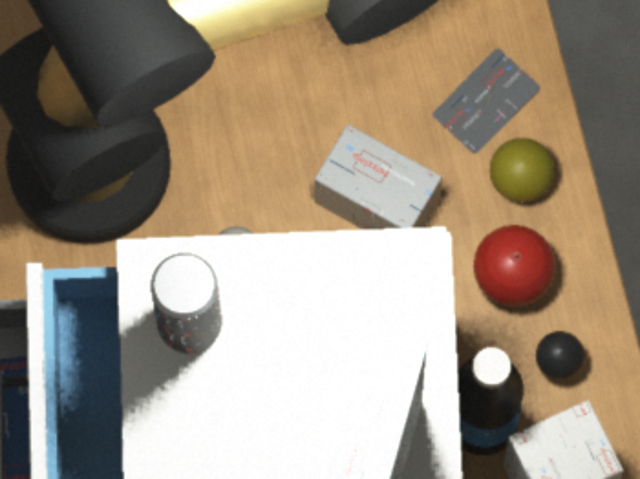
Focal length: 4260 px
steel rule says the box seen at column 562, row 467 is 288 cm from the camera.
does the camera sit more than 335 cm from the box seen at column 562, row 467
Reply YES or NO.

NO

